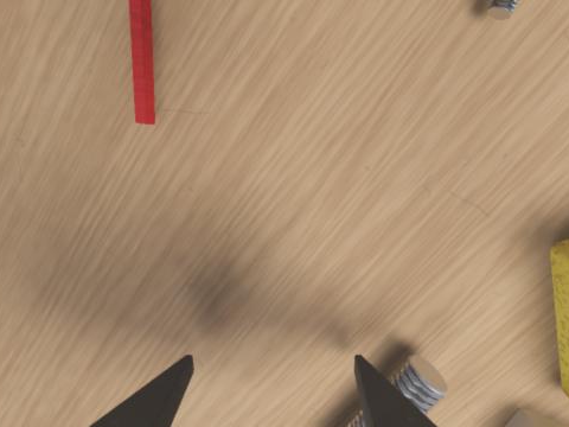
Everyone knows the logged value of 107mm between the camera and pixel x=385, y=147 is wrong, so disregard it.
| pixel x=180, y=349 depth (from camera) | 121mm |
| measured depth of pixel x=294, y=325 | 114mm |
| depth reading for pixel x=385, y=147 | 92mm |
